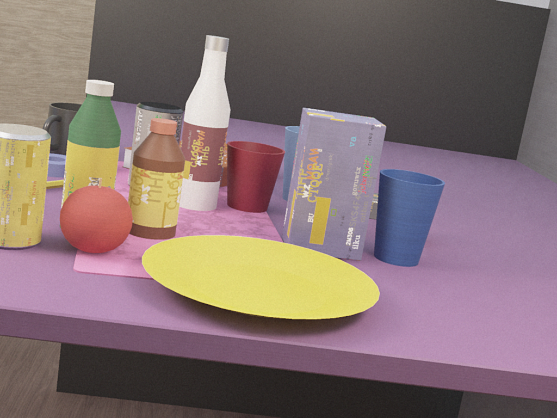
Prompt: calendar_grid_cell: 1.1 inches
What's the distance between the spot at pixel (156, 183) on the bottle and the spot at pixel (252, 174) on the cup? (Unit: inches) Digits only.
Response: 8.5

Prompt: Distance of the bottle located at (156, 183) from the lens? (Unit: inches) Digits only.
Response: 37.7

